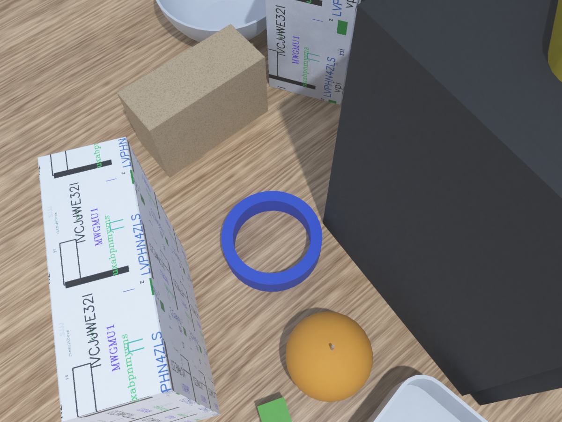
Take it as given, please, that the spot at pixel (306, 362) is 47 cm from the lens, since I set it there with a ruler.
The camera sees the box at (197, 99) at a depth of 55.9 cm.
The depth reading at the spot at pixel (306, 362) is 47 cm.
